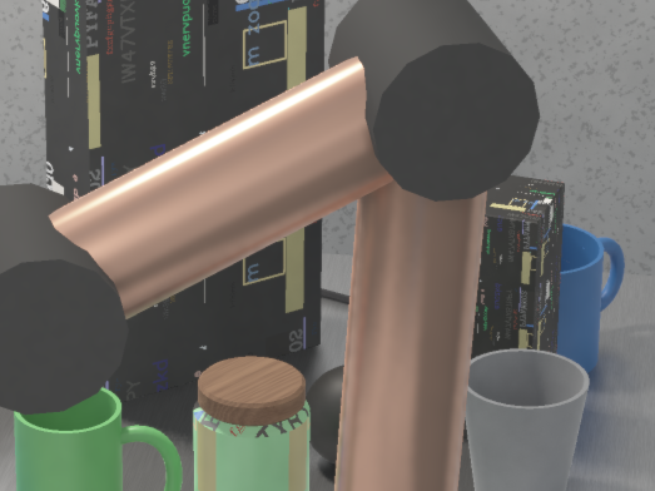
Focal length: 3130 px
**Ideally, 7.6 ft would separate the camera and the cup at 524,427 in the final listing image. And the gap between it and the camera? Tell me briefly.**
Around 6.4 ft.

